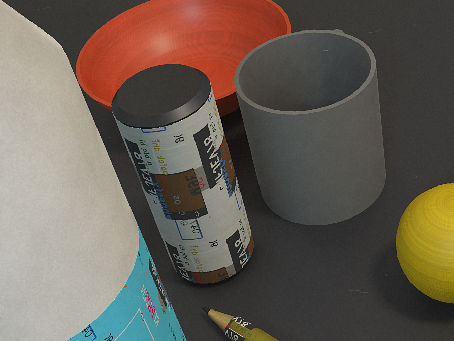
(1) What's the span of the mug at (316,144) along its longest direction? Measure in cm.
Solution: Estimated 12.7 centimeters.
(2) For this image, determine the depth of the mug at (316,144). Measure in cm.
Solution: I'd say 44.1 centimeters.
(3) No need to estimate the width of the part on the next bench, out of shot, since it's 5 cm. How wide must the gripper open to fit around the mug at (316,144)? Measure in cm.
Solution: Around 8.4 centimeters across.
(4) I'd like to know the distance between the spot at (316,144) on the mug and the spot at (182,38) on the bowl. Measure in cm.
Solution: ~25.8 centimeters
